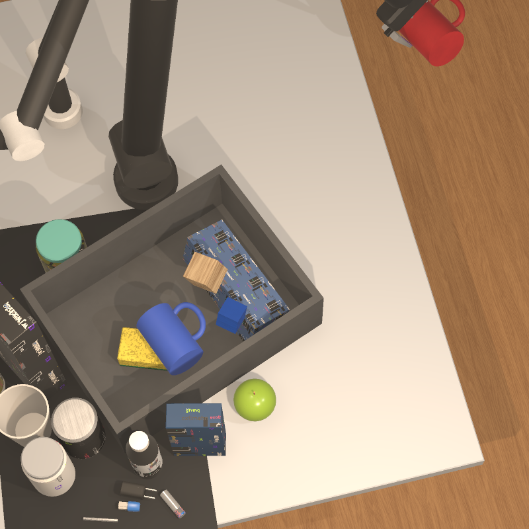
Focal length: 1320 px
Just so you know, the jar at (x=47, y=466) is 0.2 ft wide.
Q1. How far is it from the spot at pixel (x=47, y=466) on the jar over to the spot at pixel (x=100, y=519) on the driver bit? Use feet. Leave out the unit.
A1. 0.4

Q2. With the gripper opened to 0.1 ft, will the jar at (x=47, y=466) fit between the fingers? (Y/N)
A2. N

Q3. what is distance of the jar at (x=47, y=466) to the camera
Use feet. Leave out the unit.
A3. 6

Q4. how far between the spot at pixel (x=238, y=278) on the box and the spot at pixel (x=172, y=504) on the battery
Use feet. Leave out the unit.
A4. 1.1

